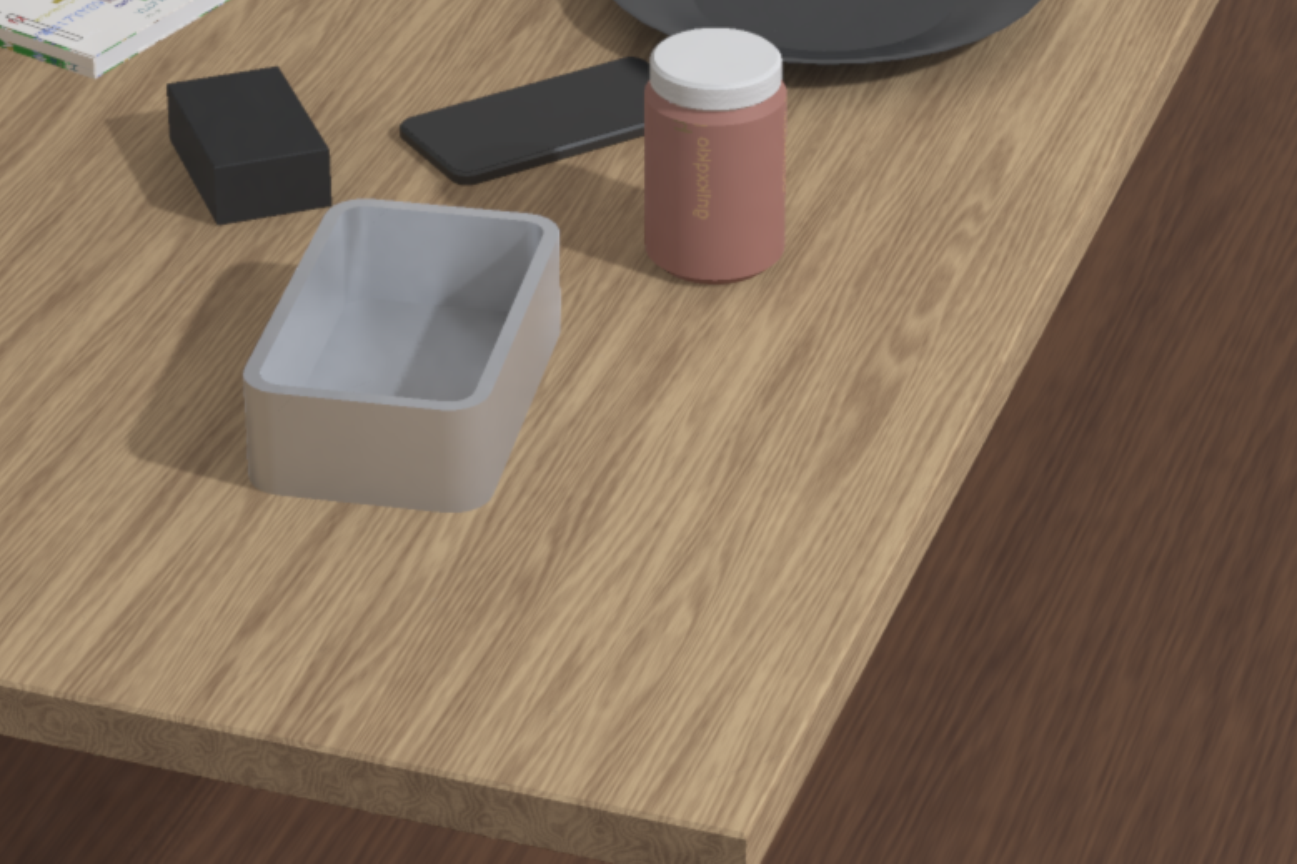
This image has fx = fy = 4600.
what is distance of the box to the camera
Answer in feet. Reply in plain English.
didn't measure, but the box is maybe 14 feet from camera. The box sits 7.7 feet from the camera.
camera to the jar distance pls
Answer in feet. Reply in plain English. Seen from the camera, the jar lies at a depth of 7.3 feet.
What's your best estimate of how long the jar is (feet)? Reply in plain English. The span of the jar along its longest direction is 0.4 feet.
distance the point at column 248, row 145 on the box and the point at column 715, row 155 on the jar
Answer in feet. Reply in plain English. As the crow flies, the point at column 248, row 145 on the box to the point at column 715, row 155 on the jar is 0.8 feet.
